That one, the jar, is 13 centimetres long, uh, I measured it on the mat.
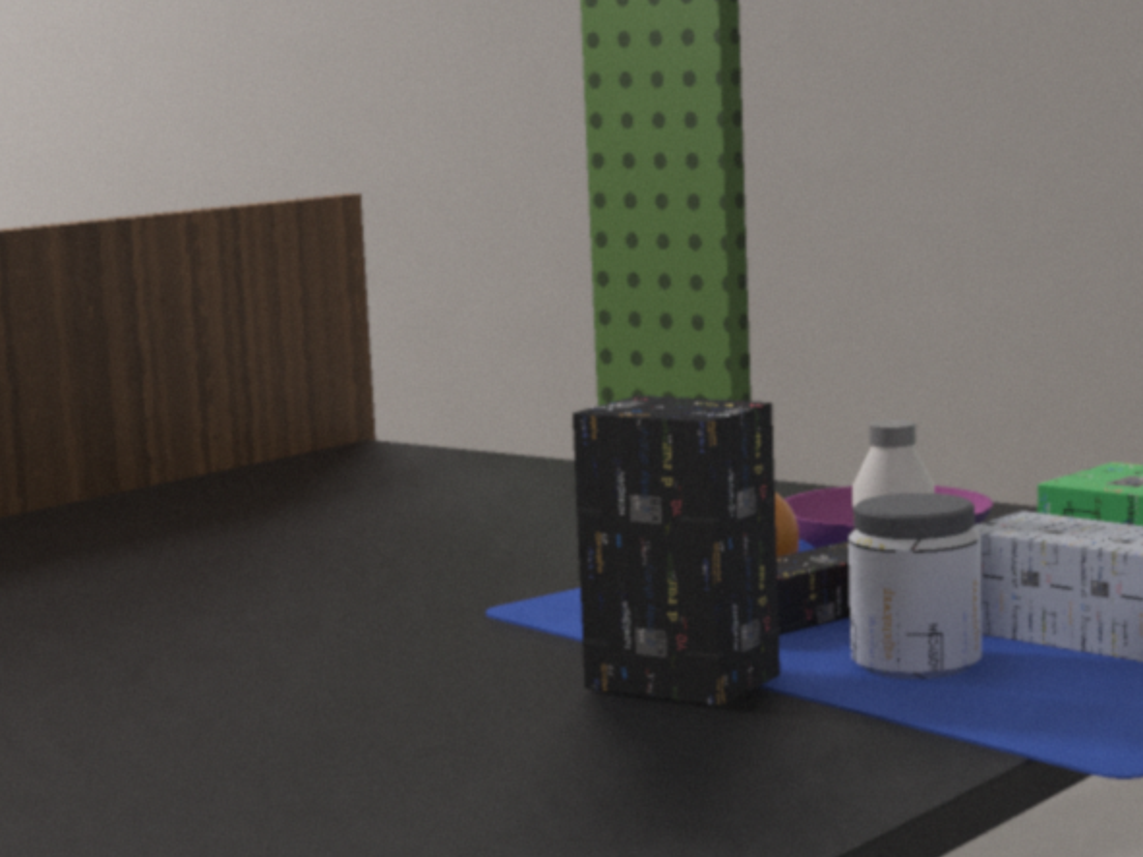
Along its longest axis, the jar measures 13 centimetres.
